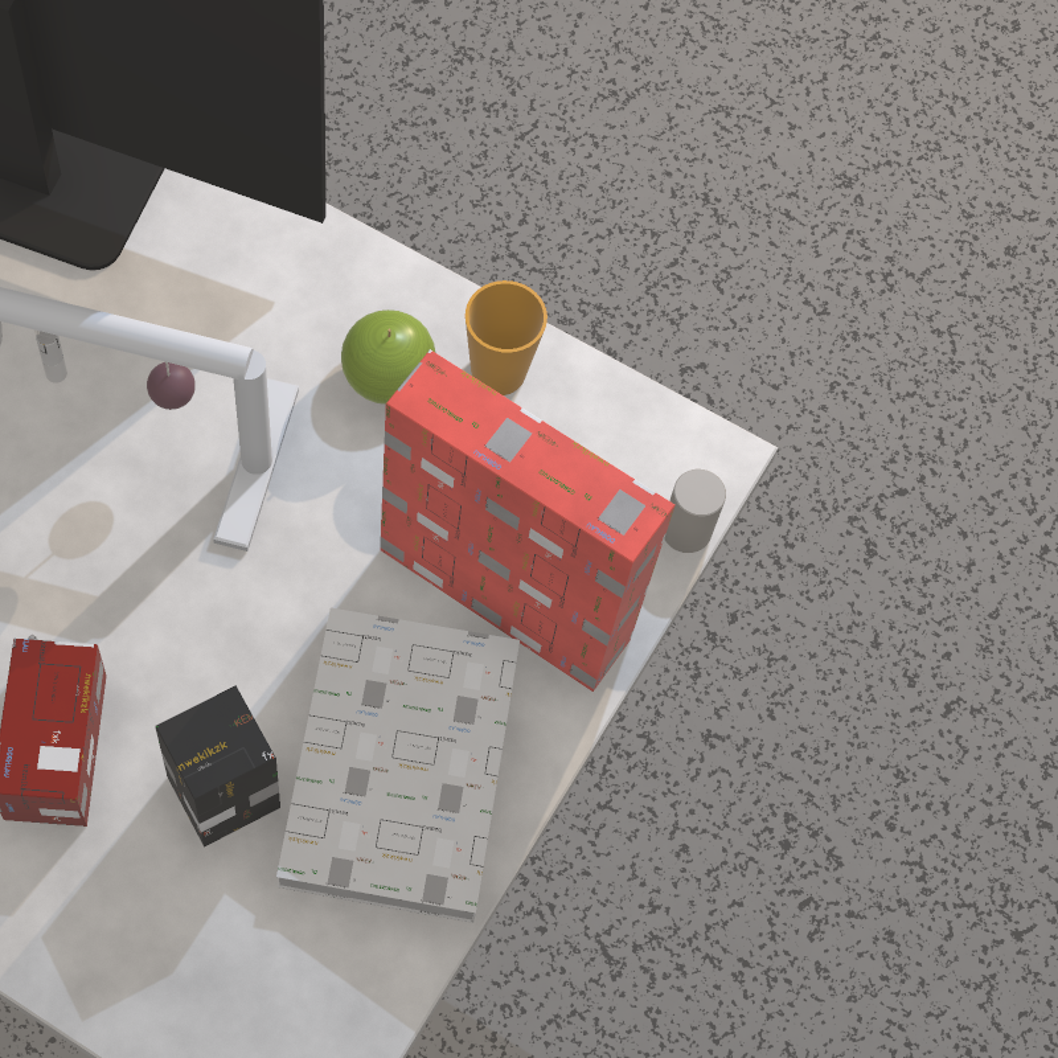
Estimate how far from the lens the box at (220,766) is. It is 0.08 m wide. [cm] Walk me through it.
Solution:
Real span = 8.0 cm (given)
Endpoints: (174, 789), (266, 741)
Apparent span = √((266 - 174)² + (789 - 741)²) = 104 px
Focal length ≈ 2190 px
Distance from the camera = focal length × real span / apparent span = 2190 × 8.0 / 104 = 168.5 cm
